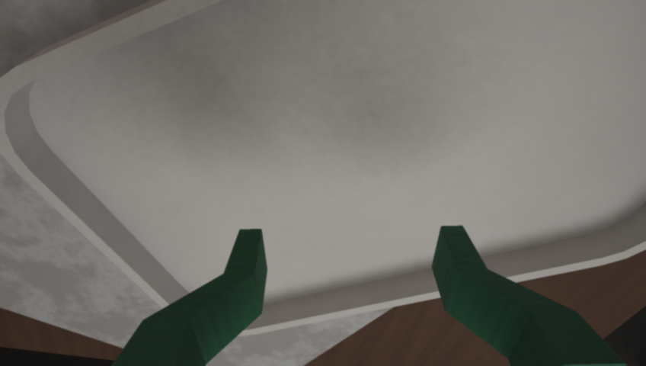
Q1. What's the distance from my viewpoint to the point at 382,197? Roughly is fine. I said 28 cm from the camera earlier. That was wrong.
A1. 19 cm

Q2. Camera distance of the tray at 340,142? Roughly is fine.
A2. 17 cm

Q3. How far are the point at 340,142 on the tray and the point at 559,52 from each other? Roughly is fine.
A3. 9 cm

